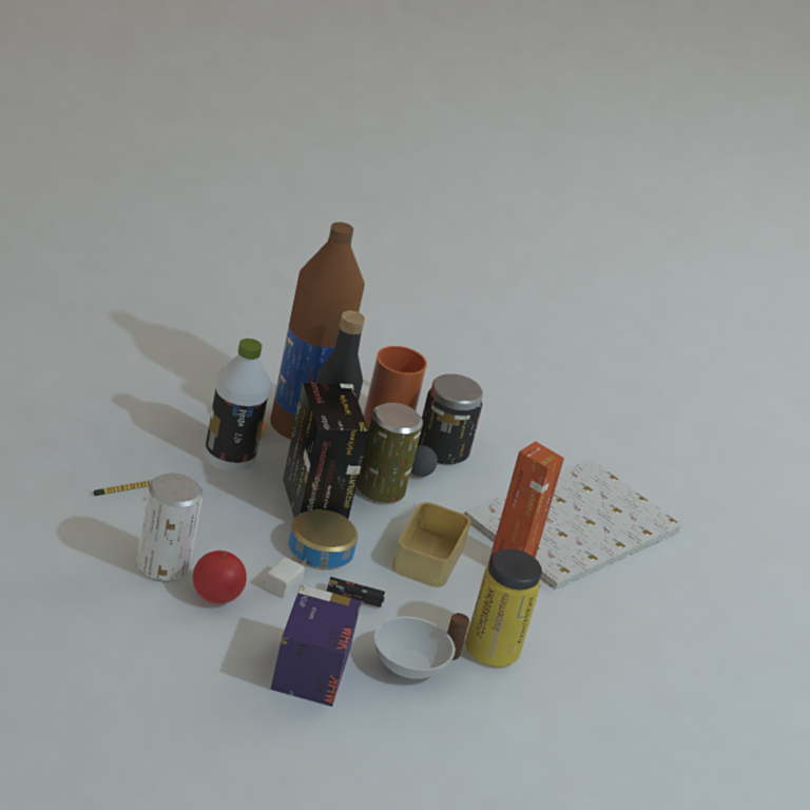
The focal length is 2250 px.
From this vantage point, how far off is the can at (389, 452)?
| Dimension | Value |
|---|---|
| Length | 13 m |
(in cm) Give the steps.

13 m can't be right, so I'll go by the picture.
Actual size ≈ 13.4 cm
Edge pixels: (377, 502), (401, 404)
Apparent size = √((401 - 377)² + (502 - 404)²) = 101 px
Depth = focal length · actual size / apparent size = 2250 · 13.4 / 101 = 298.5 cm
